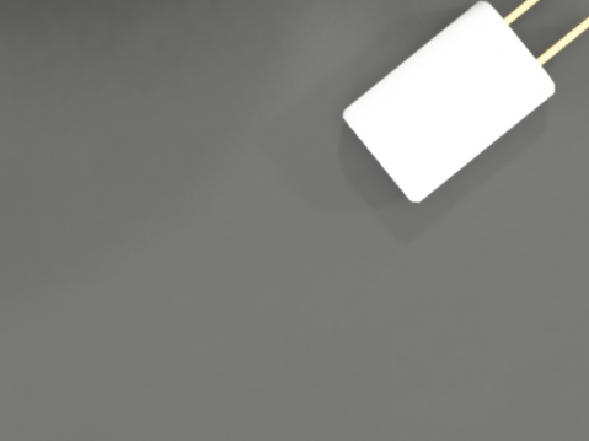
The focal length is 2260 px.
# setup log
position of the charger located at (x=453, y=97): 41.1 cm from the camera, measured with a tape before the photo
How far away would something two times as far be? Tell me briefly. It works out to 82.2 cm.
